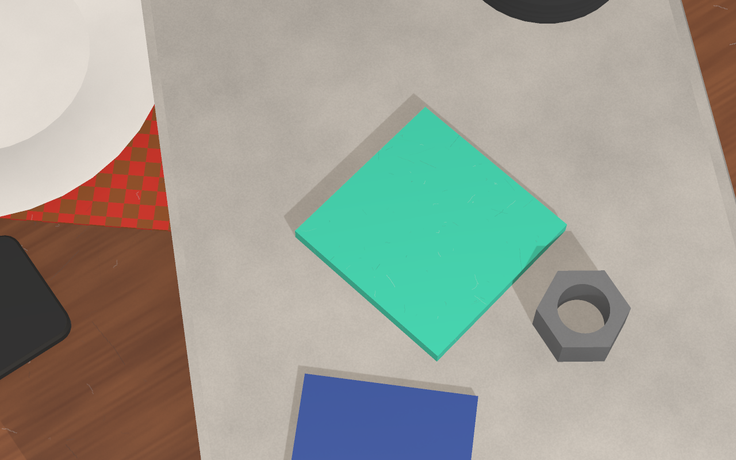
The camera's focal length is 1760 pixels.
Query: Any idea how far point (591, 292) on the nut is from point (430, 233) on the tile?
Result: 6.9 cm
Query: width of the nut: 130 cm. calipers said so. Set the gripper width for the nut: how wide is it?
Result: Roughly 3.2 cm. The 130 cm figure must have the wrong number or unit.
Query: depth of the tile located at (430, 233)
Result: 70.9 cm
